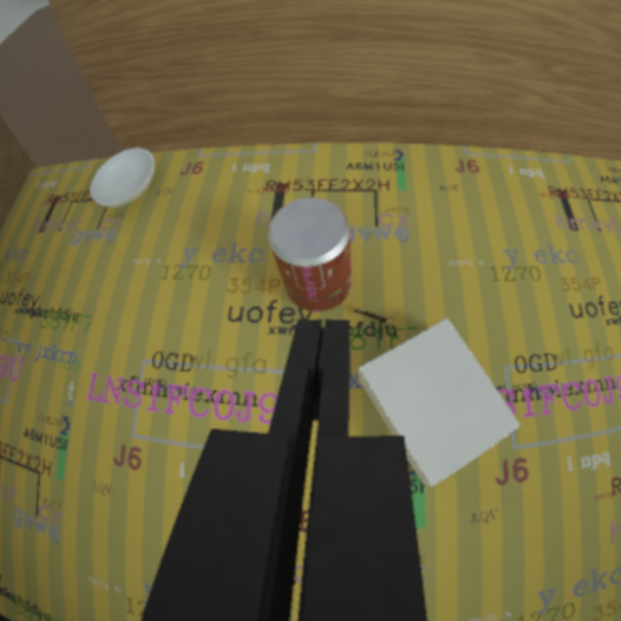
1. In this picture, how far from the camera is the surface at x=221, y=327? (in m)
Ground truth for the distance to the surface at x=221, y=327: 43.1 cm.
0.431 meters
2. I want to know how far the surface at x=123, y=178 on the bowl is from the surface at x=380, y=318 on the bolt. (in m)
0.444 meters
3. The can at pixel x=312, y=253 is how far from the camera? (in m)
0.328 meters
